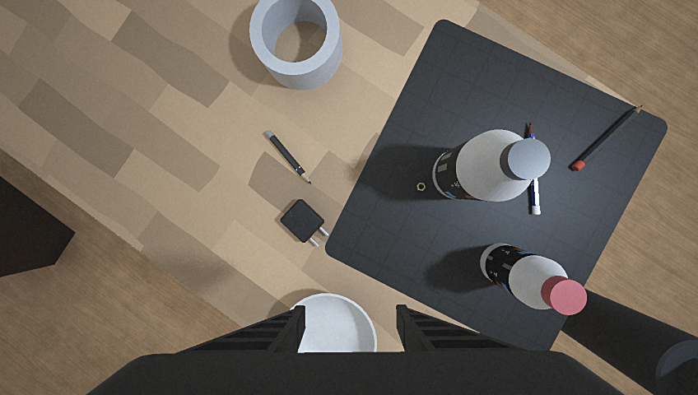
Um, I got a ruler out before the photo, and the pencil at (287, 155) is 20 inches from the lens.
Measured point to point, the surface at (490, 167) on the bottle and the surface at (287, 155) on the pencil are 13 inches apart.
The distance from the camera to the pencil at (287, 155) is 20 inches.
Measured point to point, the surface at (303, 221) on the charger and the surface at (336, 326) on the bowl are 7.8 inches apart.
